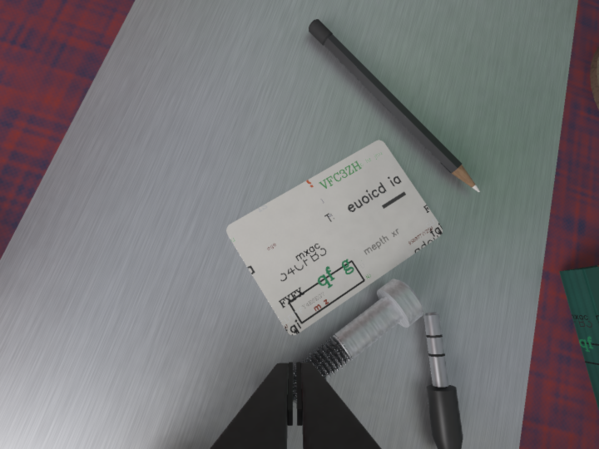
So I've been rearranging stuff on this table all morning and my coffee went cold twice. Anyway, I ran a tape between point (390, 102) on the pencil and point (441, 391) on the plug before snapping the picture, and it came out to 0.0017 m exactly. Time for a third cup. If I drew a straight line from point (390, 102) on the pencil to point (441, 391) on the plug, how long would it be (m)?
I think there's been a mix-up: it looks like 0.128 m, not 0.0017 m.

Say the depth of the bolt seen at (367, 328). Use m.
approximately 0.137 m

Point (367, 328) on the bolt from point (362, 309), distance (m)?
approximately 0.017 m

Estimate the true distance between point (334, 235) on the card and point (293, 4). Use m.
approximately 0.12 m

